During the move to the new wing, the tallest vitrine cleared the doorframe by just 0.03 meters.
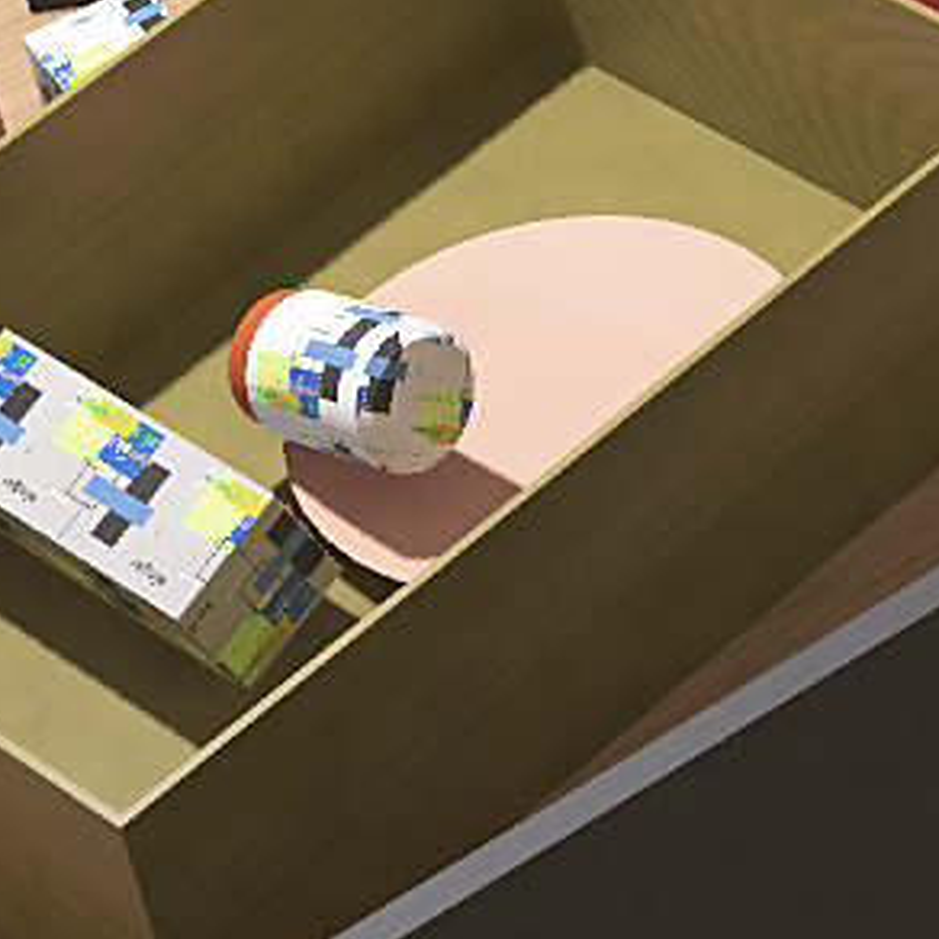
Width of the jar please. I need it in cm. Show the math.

Distance from the camera: about 328.1 cm
Edge pixels: (328, 449), (373, 308)
Size in the image = sqrt((373 - 328)^2 + (449 - 308)^2) = 148 px
Focal length: about 6850 px
True size = distance from the camera * size in the image / focal length = 328.1 * 148 / 6850 = 7.1 cm
